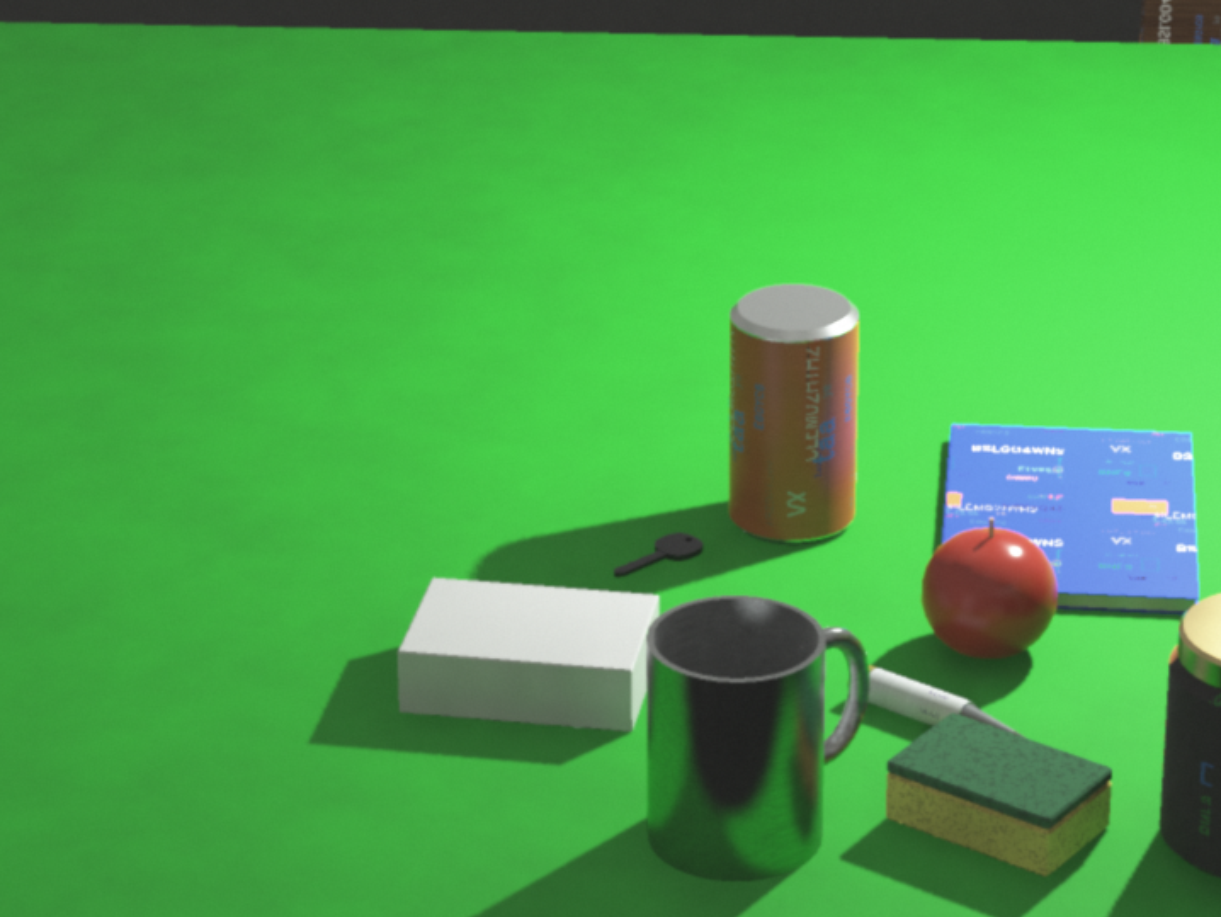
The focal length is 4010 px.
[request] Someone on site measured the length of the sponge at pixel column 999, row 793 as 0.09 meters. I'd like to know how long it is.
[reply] It's 0.09 meters.
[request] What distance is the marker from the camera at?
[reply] The depth is 1.73 meters.
